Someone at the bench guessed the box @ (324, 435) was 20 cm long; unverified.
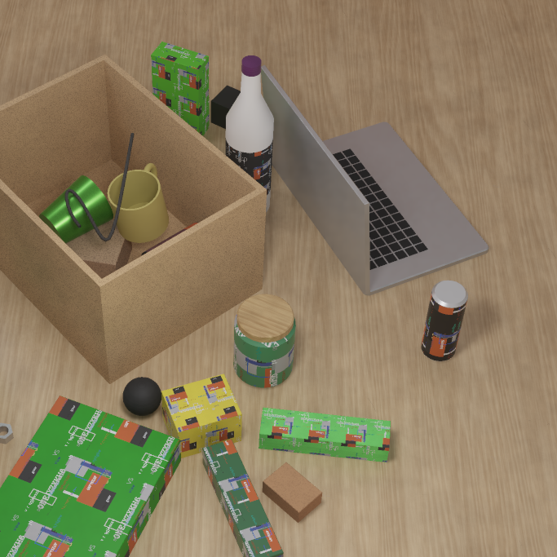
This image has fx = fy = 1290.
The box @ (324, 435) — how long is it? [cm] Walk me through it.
Depth ≈ 183.0 cm
Edges: (260, 427), (389, 441)
Span in the image = √((389 - 260)² + (441 - 427)²) = 130 px
True span = depth × span in the image / focal length = 183.0 × 130 / 1290 = 18.4 cm
